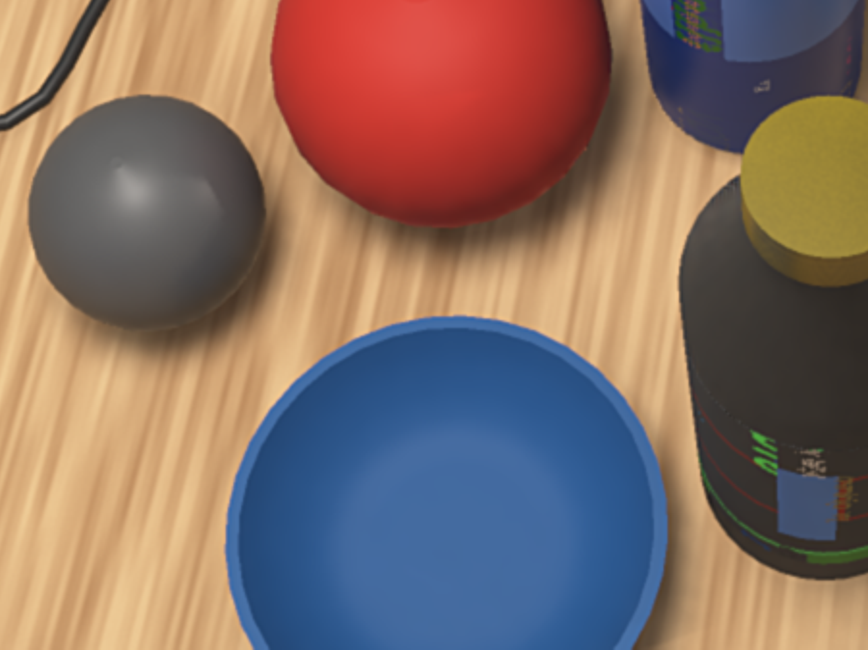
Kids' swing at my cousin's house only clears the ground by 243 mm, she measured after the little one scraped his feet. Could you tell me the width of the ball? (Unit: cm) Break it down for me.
Distance: about 53.4 cm
Endpoints: (29, 213), (265, 213)
Apparent span = 265 - 29 = 236 px
Focal length: about 2270 px
True span = distance * apparent span / focal length = 53.4 * 236 / 2270 = 5.6 cm
